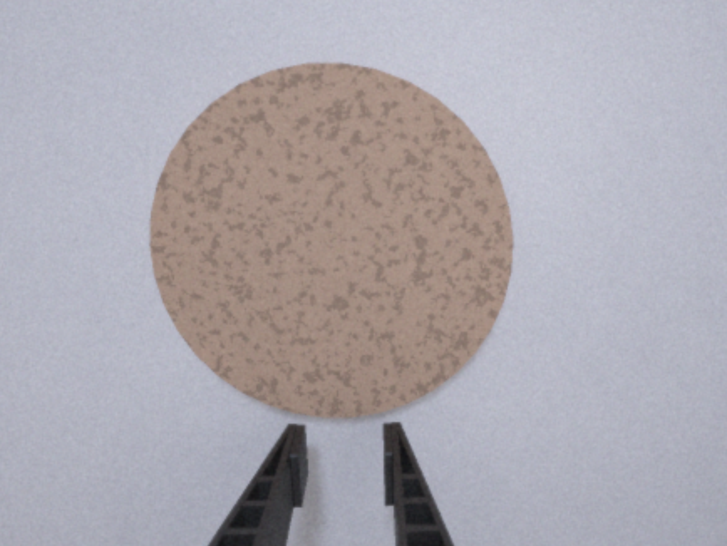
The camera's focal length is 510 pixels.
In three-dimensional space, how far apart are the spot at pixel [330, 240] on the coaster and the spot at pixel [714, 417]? about 12.9 cm
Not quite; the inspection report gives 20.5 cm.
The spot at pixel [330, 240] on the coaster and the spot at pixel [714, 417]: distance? 20.5 cm
